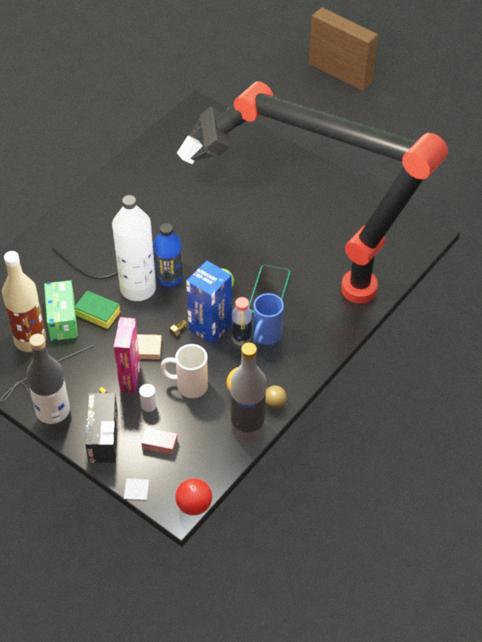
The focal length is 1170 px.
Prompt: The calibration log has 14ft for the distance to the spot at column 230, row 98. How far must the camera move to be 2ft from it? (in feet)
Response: 12ft

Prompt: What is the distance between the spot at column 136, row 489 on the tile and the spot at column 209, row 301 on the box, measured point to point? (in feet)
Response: 1.4ft

